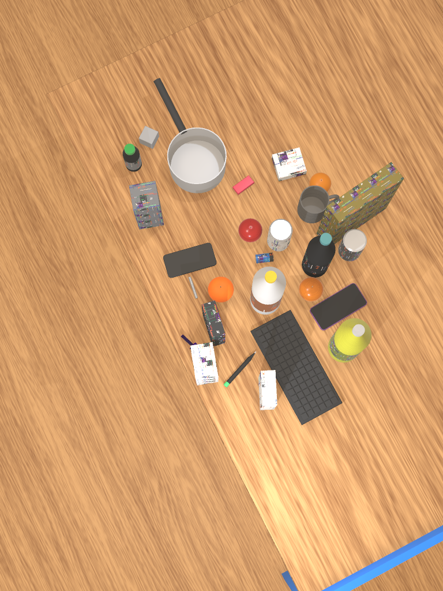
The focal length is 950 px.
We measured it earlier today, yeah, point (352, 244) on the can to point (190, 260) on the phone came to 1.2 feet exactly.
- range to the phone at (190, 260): 7 feet
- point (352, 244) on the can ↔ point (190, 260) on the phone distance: 1.2 feet
